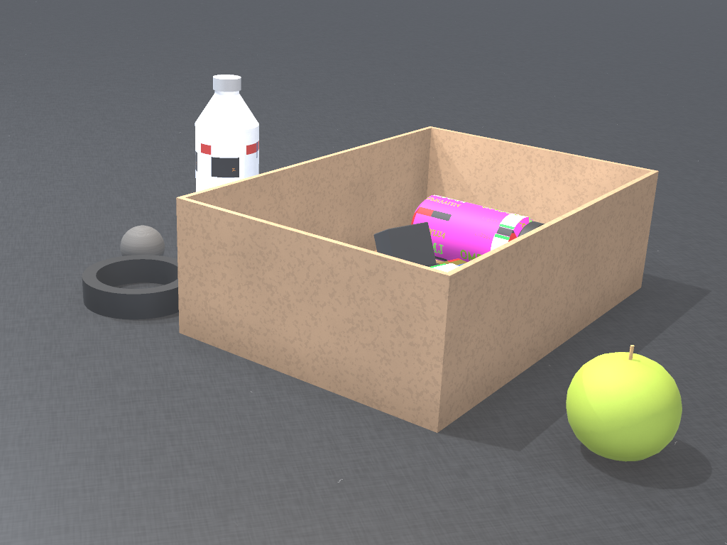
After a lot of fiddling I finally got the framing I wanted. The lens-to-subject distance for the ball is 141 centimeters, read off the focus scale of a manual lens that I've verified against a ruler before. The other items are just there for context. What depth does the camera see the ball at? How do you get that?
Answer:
Depth ~ 141.0 cm (from the question)
No estimate is needed, so the answer is 141.0 cm.
